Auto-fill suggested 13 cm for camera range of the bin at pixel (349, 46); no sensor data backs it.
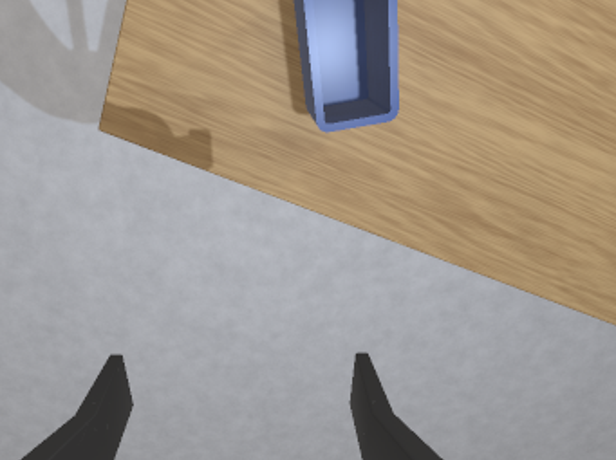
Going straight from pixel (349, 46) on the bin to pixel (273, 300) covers 106 cm.
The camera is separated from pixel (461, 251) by 54 cm.
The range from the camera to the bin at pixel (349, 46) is 43 cm.
